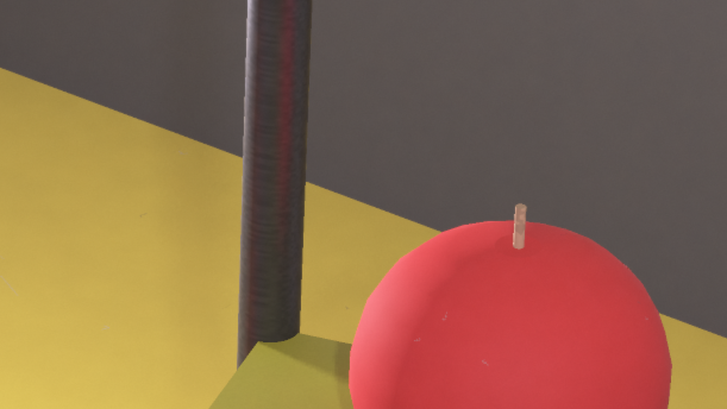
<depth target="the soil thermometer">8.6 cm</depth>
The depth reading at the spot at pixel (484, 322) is 103.6 cm.
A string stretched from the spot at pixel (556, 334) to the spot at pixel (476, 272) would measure 2.4 cm.
